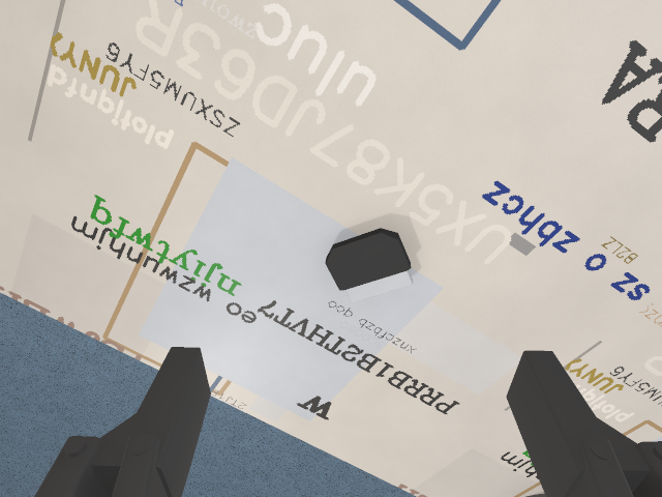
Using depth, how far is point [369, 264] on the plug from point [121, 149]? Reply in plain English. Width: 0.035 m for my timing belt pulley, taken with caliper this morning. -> It's about 0.132 m.
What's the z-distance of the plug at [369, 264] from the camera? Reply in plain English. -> I'd estimate 0.215 m.
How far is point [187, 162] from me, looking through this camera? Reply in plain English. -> Maybe 0.206 m.
